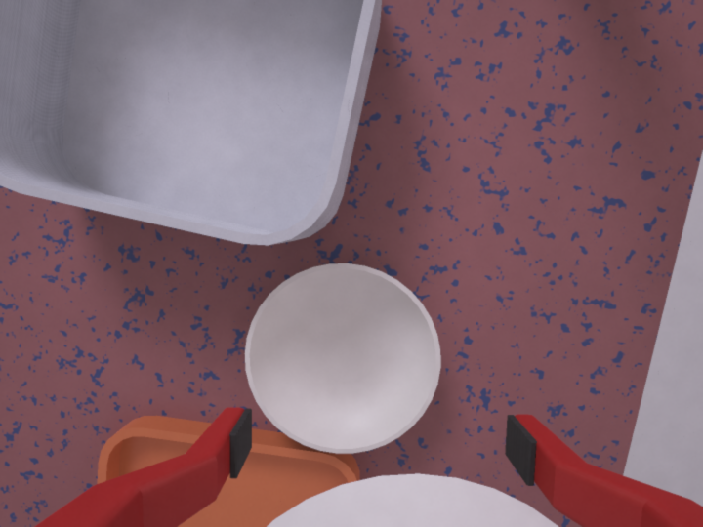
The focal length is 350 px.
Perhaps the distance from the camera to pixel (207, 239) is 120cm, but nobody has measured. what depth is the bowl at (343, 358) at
24.6cm.
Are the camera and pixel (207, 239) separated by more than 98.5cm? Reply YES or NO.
NO.
